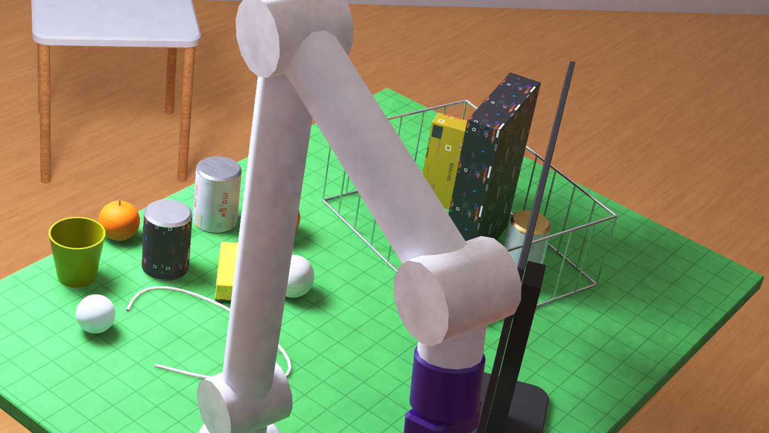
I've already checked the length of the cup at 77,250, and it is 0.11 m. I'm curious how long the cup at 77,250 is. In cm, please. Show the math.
True span: about 11.0 cm, as given
So the length is 11.0 cm.
